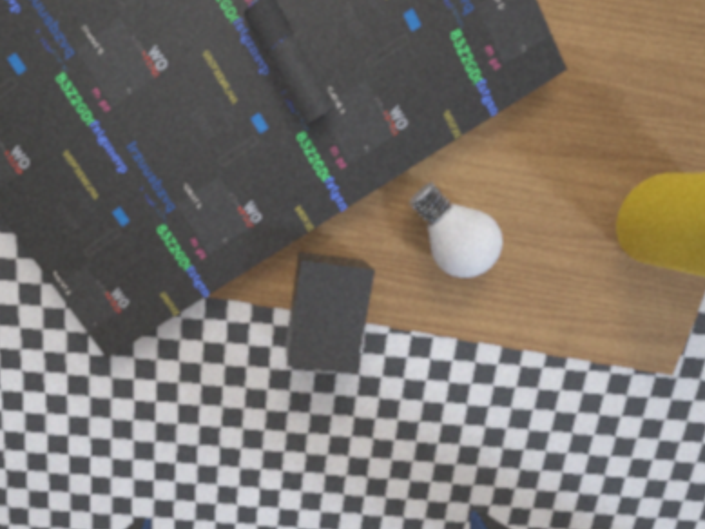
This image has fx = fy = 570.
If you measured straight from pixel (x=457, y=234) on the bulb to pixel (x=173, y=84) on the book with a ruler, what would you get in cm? 13.8cm.
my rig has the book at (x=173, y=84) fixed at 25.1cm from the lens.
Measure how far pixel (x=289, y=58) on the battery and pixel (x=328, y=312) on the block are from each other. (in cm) 10.4cm.
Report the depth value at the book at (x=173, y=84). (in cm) 25.1cm.
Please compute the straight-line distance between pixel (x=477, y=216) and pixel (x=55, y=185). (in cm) 18.8cm.
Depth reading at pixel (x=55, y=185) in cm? 24.9cm.
